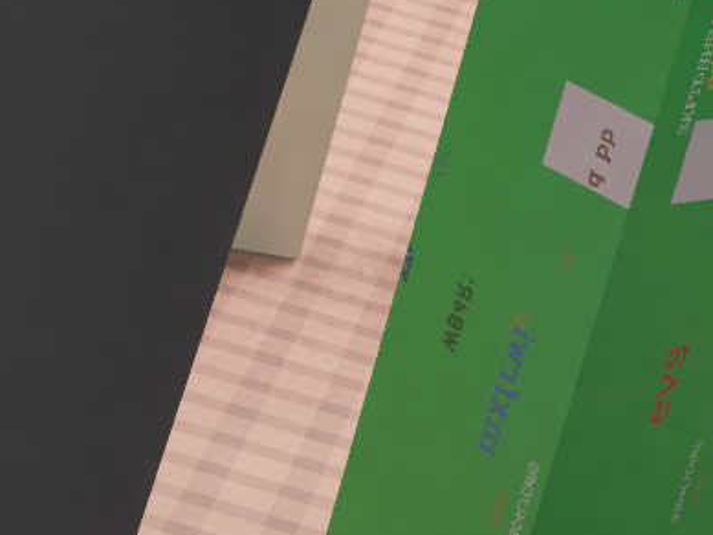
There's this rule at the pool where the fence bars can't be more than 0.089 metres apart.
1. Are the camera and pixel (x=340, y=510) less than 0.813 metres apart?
no
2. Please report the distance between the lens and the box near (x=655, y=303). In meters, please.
1.008 metres
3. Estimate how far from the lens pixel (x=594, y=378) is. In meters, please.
1.002 metres
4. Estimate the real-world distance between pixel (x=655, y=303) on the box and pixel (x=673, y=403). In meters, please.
0.035 metres
